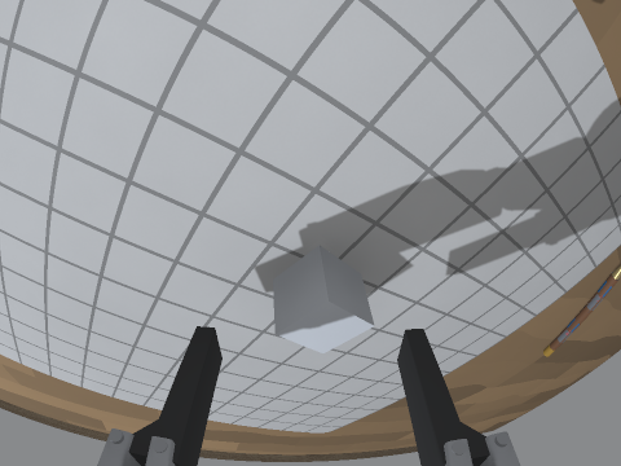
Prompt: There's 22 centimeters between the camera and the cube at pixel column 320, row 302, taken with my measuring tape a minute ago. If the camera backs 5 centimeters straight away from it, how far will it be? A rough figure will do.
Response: 27 centimeters

